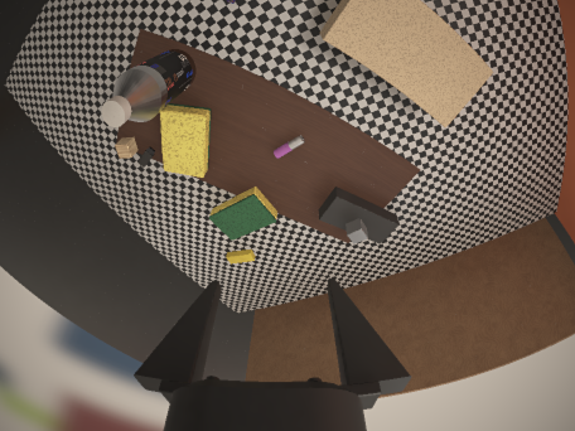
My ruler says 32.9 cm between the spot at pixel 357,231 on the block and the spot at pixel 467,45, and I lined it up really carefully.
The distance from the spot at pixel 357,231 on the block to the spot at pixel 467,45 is 32.9 cm.
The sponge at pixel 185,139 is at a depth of 39.5 cm.
